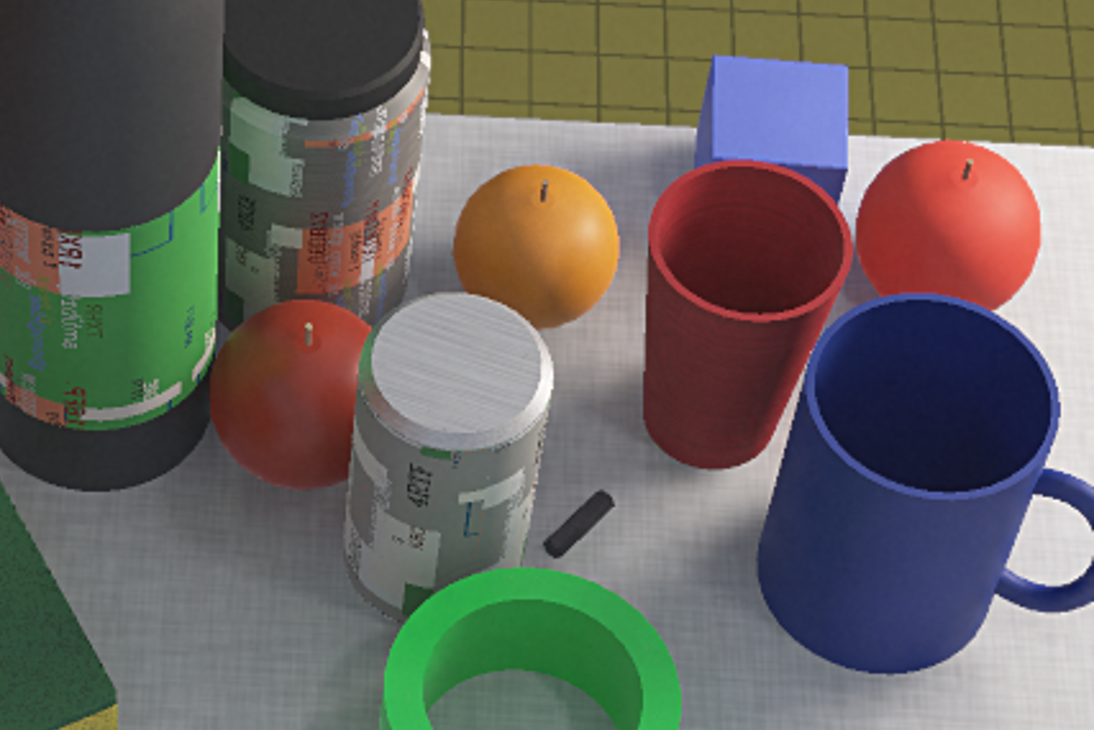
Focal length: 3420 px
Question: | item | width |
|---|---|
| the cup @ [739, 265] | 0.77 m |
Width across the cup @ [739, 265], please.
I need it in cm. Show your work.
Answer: 0.77 m can't be right, so I'll go by the picture.
Distance ≈ 120.9 cm
Opposite edges: (647, 310), (827, 318)
Size in the image = sqrt((827 - 647)^2 + (318 - 310)^2) = 180 px
Actual size = distance * size in the image / focal length = 120.9 * 180 / 3420 = 6.4 cm
